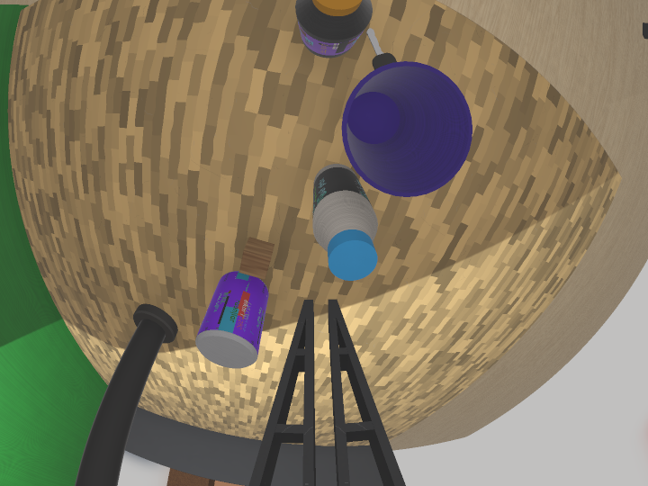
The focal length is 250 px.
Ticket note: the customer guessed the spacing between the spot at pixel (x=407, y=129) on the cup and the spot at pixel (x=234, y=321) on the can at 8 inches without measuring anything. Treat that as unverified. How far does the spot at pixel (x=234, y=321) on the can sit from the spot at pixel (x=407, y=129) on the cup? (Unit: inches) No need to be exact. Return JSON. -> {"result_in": 10}
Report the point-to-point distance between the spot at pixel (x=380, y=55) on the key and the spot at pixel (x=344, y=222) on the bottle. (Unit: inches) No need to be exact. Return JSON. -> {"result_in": 7}
